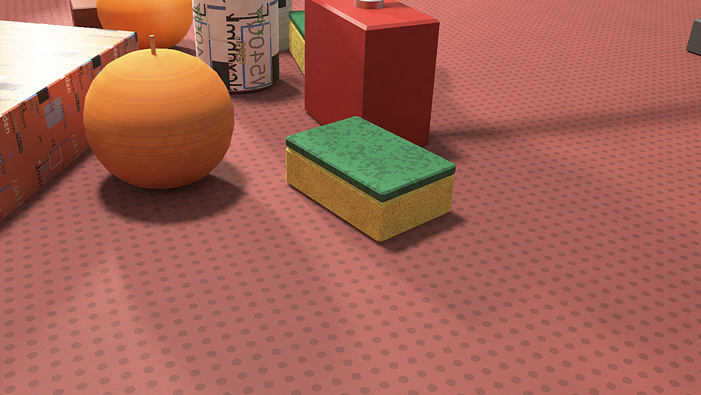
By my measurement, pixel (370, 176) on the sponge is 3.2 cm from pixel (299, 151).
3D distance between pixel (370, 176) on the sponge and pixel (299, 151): 3.2 cm.
